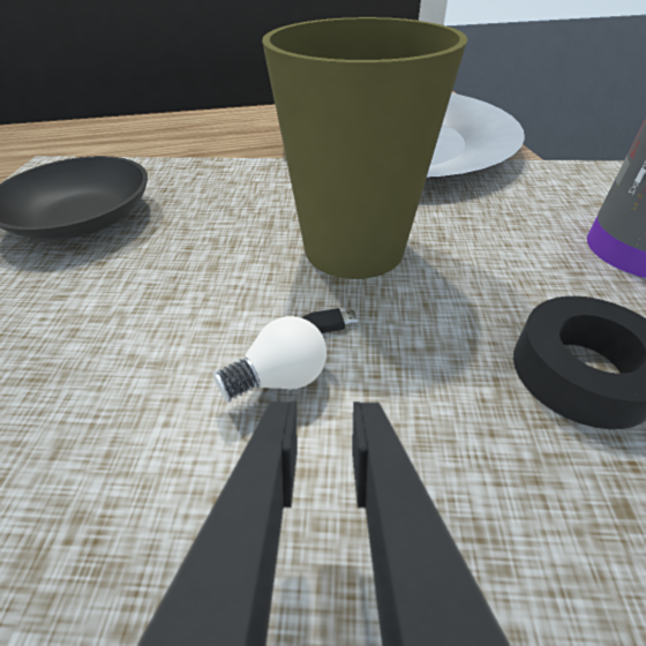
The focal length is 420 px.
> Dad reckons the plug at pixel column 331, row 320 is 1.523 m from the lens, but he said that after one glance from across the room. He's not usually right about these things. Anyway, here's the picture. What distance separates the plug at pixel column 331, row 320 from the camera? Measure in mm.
200
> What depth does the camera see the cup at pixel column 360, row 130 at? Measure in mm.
166
